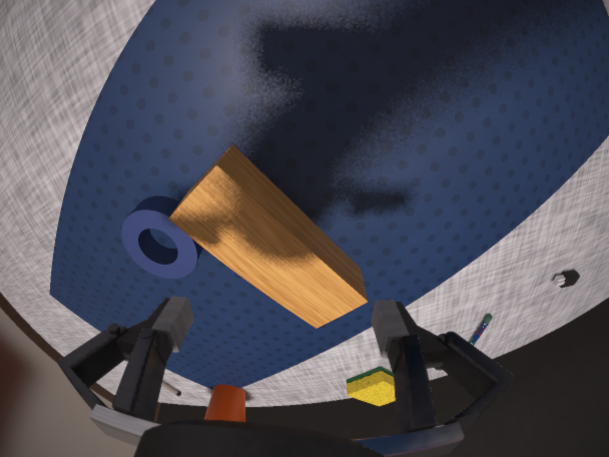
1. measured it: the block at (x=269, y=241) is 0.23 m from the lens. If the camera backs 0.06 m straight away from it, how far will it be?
That comes to 0.29 m.
